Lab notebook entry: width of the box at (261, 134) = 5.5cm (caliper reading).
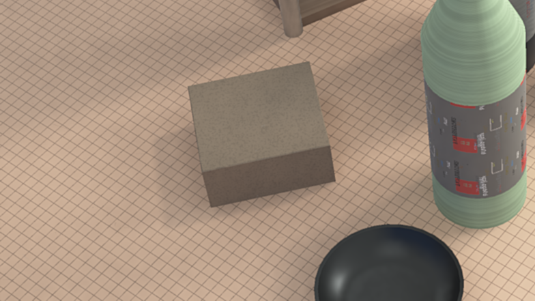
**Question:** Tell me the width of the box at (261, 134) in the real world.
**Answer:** 5.5cm

